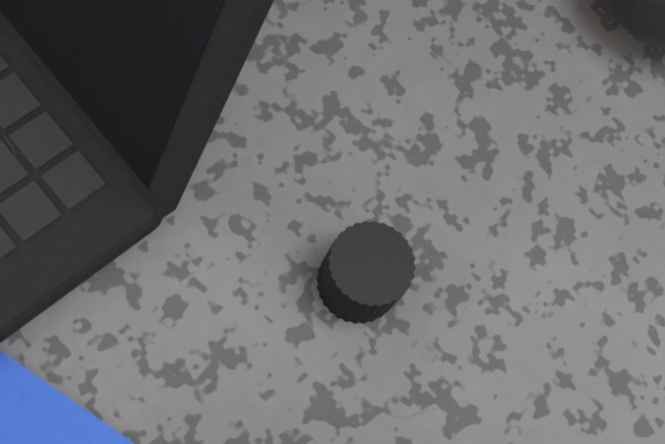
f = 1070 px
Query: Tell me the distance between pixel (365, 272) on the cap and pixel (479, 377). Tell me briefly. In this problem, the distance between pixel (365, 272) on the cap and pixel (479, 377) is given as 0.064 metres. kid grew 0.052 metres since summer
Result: From pixel (365, 272) on the cap to pixel (479, 377) it is 0.064 metres.
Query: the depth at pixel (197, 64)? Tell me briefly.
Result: Pixel (197, 64) is at a depth of 0.312 metres.
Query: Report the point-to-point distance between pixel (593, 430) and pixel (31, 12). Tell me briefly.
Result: The distance from pixel (593, 430) to pixel (31, 12) is 0.254 metres.
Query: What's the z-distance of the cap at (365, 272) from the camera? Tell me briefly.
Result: The range from the camera to the cap at (365, 272) is 0.376 metres.
